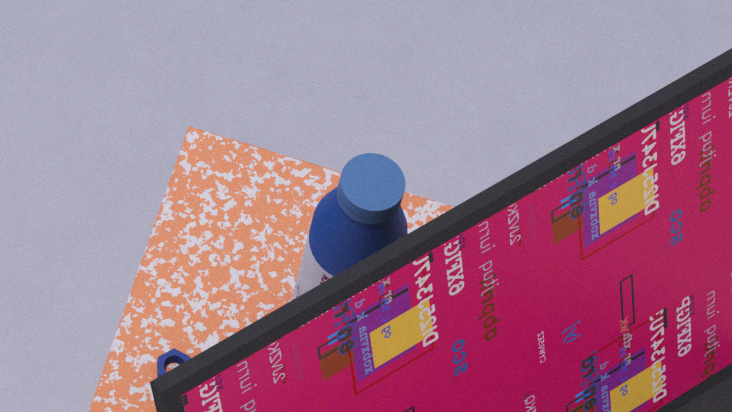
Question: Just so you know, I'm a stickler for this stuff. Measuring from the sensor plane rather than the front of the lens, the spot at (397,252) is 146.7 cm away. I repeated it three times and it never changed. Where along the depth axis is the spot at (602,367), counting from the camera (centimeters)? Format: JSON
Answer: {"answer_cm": 163.7}

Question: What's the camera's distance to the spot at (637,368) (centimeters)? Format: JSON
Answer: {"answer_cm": 166}

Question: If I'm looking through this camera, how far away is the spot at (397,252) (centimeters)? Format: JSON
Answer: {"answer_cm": 146.7}

